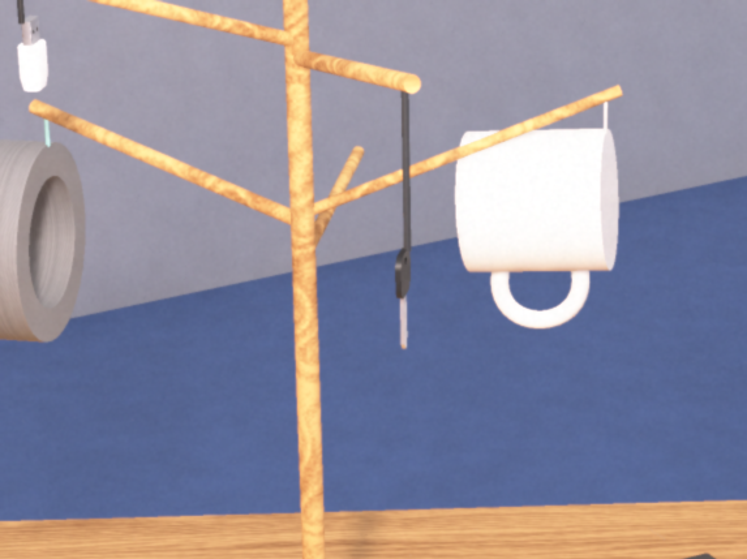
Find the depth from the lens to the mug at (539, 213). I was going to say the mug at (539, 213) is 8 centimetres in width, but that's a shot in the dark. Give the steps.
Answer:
Real size ≈ 9.1 cm
Edges: (458, 228), (617, 228)
Size in the image = 617 - 458 = 159 px
Focal length ≈ 2270 px
Depth = focal length · real size / size in the image = 2270 · 9.1 / 159 = 129.9 cm
